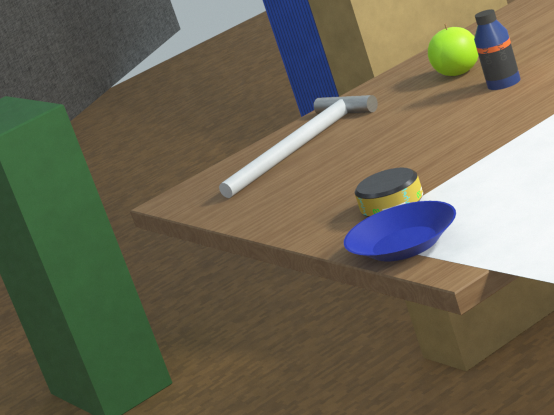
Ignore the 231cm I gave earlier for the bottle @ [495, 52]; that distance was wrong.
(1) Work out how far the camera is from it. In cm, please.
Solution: 223cm
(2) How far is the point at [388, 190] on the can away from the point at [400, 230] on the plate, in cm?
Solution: 7cm
